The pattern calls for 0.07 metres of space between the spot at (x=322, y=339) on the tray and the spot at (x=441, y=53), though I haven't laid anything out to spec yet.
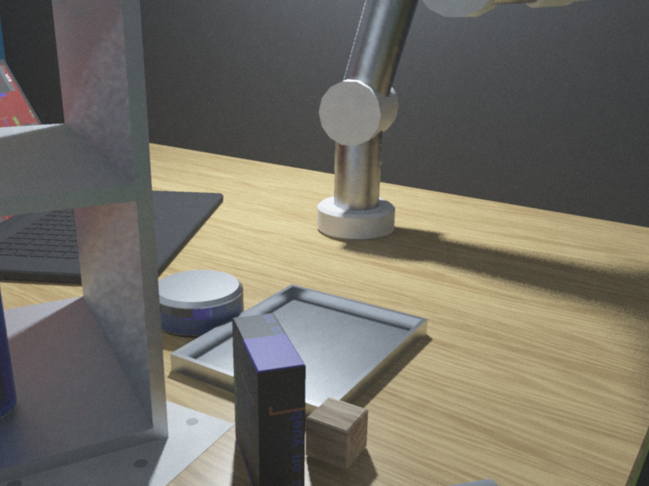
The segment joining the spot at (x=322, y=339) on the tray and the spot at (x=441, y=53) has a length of 0.61 metres.
